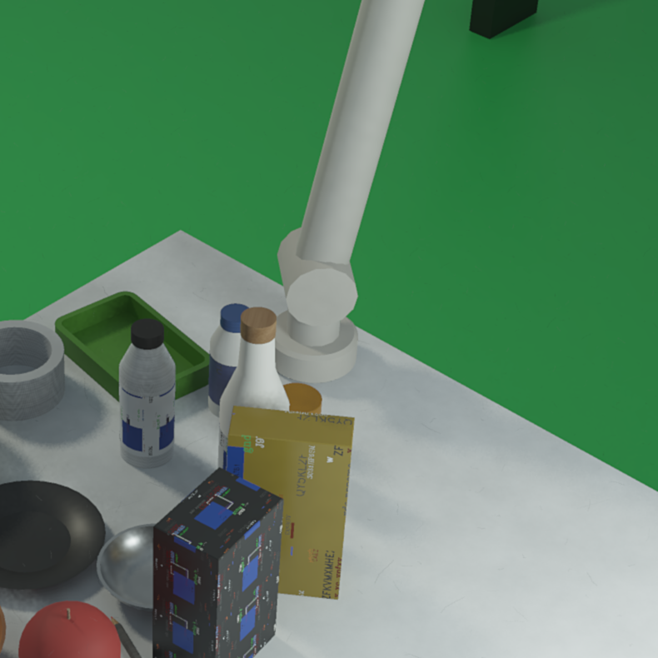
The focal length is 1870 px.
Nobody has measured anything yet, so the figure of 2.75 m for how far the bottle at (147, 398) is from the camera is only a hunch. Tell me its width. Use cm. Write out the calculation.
Distance ≈ 171.6 cm
Endpoints: (119, 393), (174, 393)
Apparent span = 174 - 119 = 55 px
Actual span = distance * apparent span / focal length = 171.6 * 55 / 1870 = 5.0 cm
